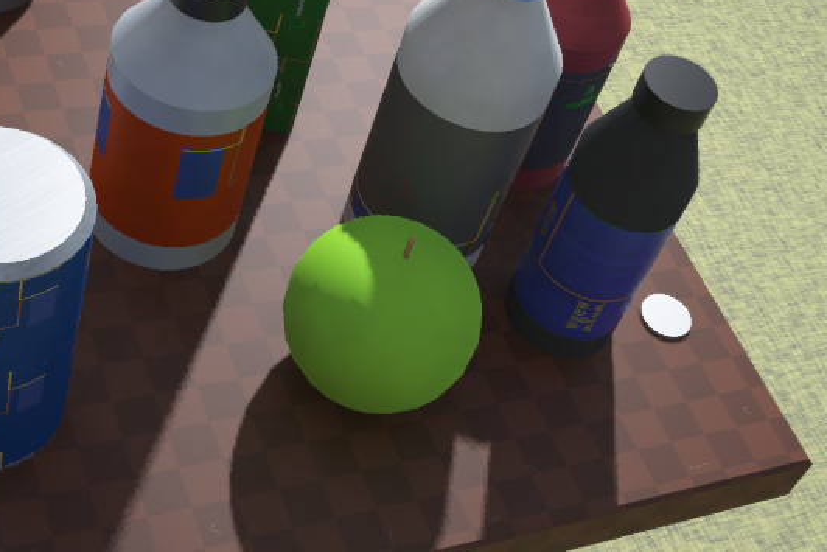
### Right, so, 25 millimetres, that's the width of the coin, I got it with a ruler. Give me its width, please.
25 millimetres

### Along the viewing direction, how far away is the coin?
Around 752 millimetres

